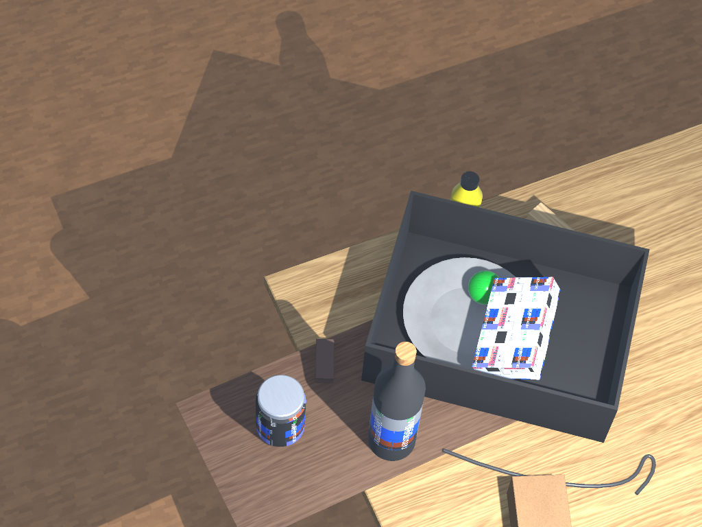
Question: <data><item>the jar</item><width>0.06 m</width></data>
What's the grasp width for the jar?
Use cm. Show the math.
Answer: Physical size ≈ 6.0 cm, as given
Answer: 6.0 cm
